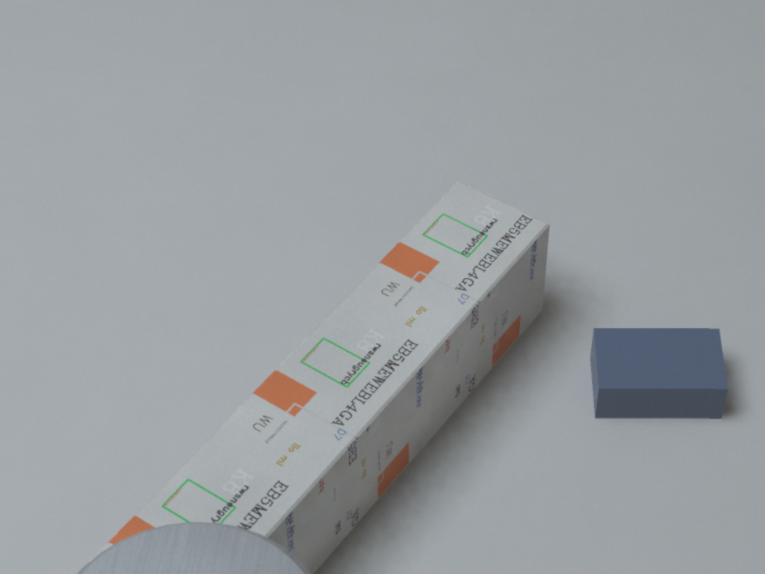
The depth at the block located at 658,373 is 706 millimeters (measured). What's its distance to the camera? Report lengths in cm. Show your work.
Distance = 70.6 cm, as given
There's nothing to calculate: the depth is 70.6 cm.
